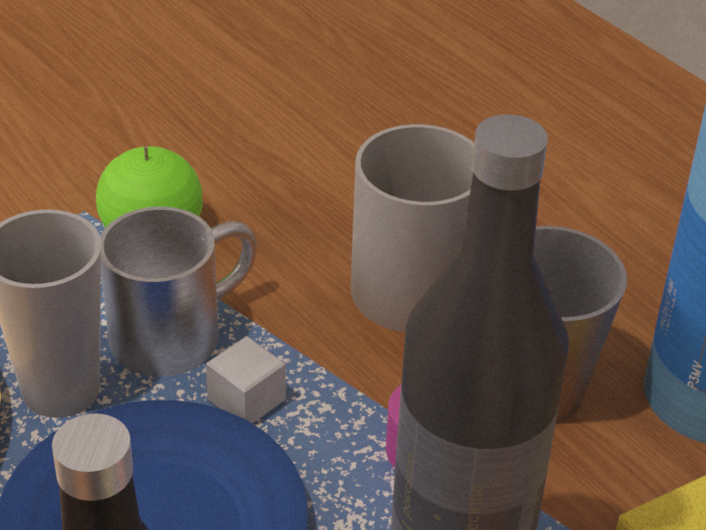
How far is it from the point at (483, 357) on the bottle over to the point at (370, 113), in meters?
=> Approx. 0.508 metres
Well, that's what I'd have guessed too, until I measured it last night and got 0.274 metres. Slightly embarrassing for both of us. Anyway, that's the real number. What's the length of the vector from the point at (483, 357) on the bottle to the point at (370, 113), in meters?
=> 0.274 metres
